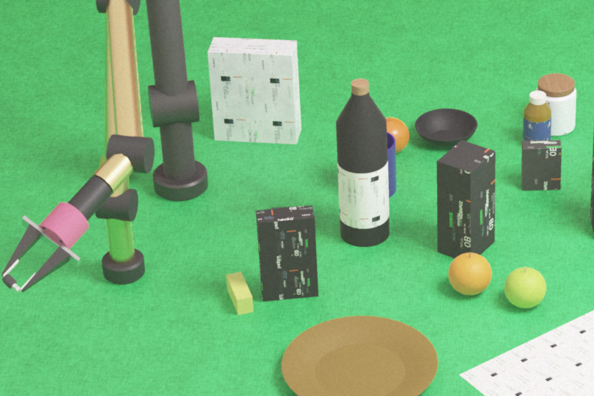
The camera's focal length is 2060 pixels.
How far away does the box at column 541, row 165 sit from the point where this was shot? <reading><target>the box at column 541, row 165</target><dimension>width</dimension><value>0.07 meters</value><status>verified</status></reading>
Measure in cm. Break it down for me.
Actual span = 7.0 cm (your figure)
Edge pixels: (521, 165), (561, 165)
Apparent span = 561 - 521 = 40 px
Depth = focal length * actual span / apparent span = 2060 * 7.0 / 40 = 360.5 cm
